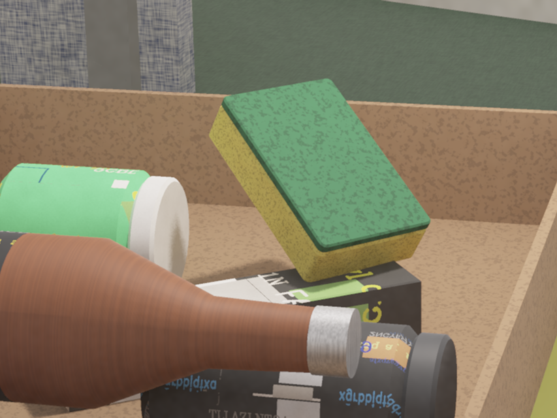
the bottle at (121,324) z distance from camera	845 mm
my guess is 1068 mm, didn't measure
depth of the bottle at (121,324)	845 mm
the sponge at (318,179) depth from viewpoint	1046 mm
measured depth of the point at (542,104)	4147 mm
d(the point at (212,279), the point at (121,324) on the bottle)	303 mm
